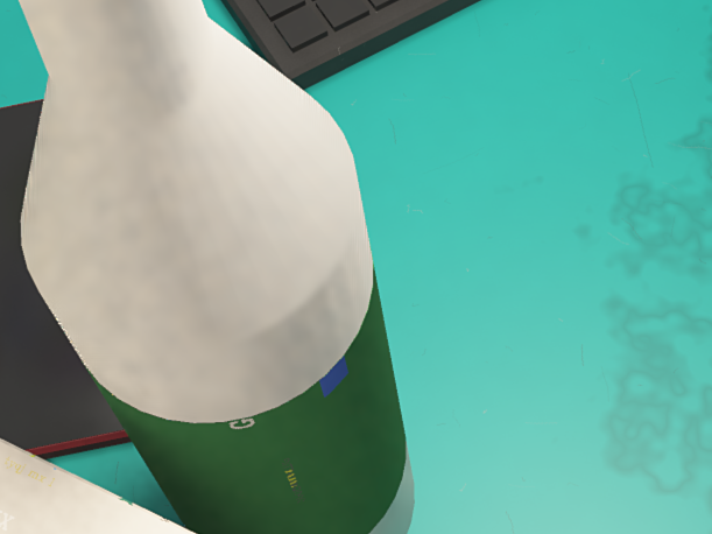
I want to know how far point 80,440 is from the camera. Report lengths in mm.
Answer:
479
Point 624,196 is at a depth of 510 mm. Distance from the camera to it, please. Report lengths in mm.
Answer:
510
